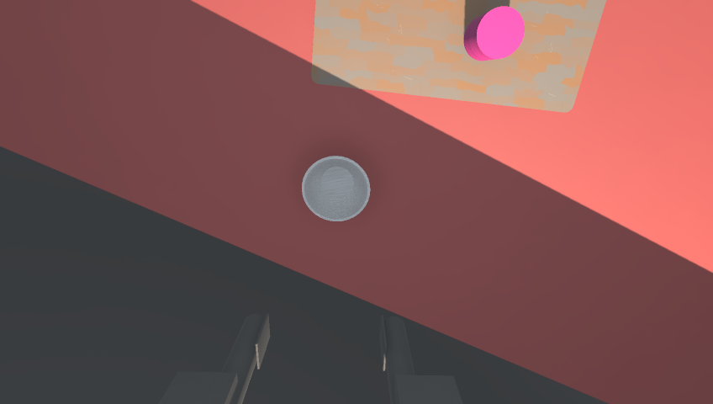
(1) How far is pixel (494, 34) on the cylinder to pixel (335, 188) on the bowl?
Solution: approximately 9.4 inches
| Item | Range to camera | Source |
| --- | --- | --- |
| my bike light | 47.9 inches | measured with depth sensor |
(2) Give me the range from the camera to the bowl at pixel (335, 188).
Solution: approximately 17.1 inches
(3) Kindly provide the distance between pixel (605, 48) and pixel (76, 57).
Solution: approximately 23.3 inches
